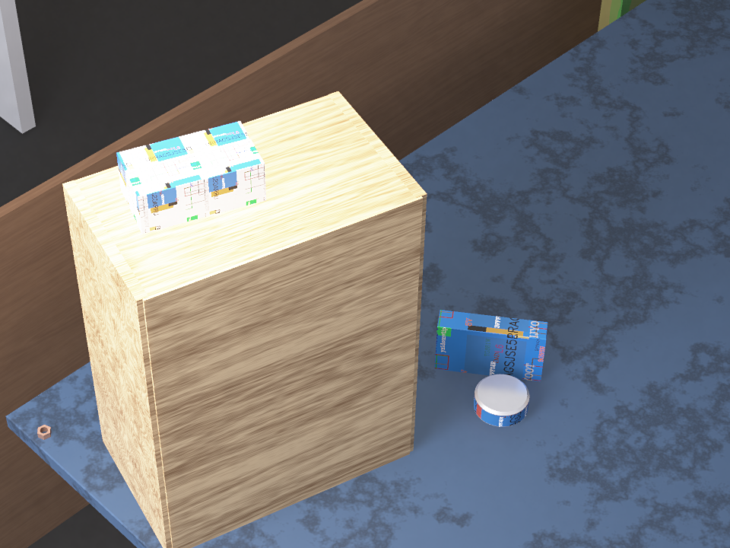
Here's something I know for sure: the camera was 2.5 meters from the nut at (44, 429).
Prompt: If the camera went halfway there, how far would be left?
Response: 1.25 meters

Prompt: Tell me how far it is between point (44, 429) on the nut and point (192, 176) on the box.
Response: 0.64 meters

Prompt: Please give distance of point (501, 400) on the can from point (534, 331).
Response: 0.12 meters

